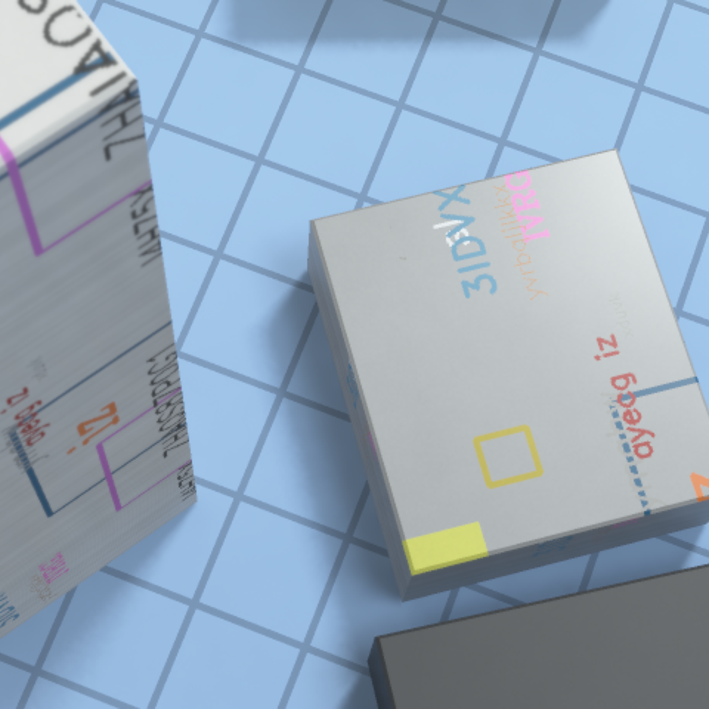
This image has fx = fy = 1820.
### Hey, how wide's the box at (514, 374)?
0.076 meters

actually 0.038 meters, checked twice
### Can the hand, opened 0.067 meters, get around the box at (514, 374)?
yes

